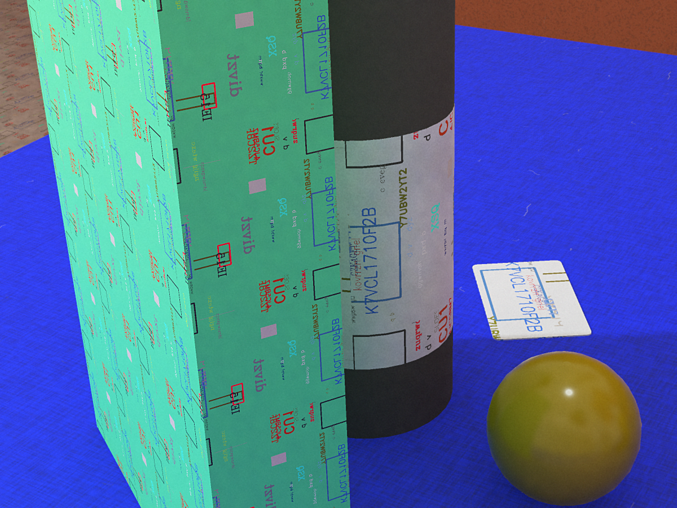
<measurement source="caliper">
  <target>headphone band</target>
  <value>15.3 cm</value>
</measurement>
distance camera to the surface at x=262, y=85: 35 cm
